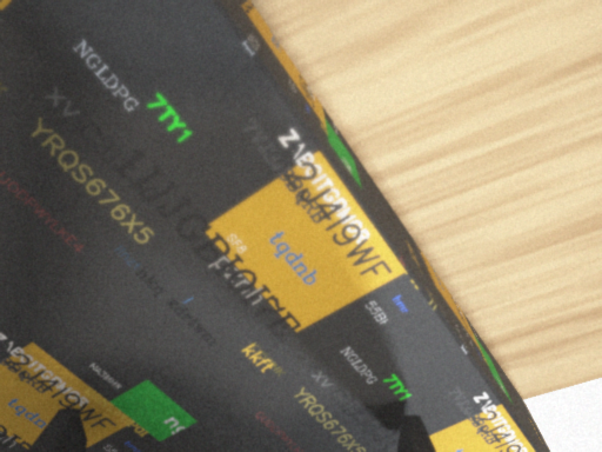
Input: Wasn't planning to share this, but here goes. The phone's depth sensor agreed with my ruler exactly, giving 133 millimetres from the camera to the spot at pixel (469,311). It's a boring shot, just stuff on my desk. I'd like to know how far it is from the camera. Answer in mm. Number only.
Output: 133
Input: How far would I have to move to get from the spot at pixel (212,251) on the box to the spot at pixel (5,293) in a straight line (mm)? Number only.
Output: 40
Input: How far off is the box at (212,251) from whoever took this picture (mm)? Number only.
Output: 83
